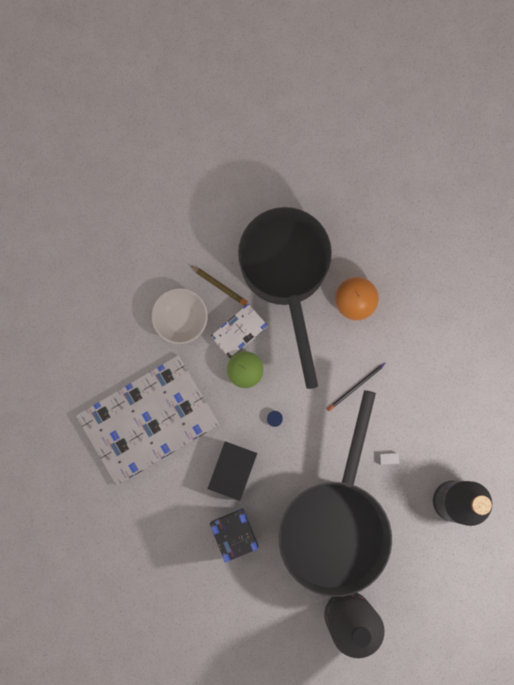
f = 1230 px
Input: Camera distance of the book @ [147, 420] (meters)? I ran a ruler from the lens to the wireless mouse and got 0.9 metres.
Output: 2.28 metres
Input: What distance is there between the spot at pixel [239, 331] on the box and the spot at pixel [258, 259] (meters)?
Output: 0.15 metres
